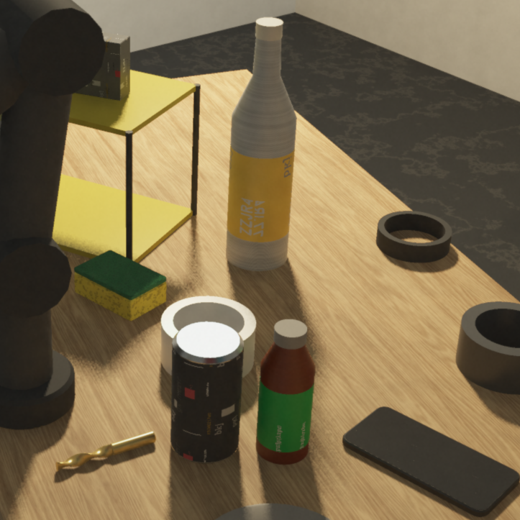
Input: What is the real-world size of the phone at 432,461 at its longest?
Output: 15.7 centimetres
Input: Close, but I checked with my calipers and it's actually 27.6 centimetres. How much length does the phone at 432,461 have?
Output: 27.6 centimetres
